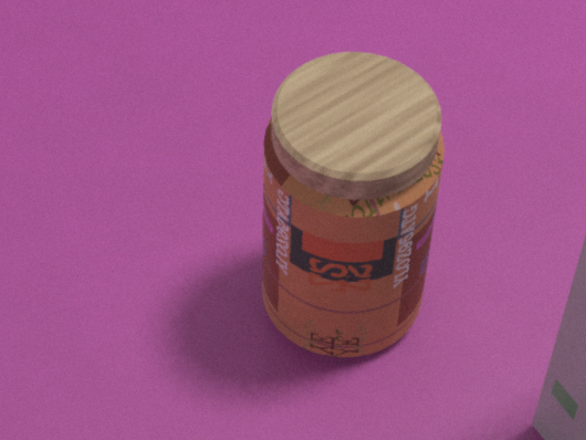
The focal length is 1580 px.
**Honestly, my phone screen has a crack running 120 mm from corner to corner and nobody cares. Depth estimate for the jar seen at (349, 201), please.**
580 mm

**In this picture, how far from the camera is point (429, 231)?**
621 mm

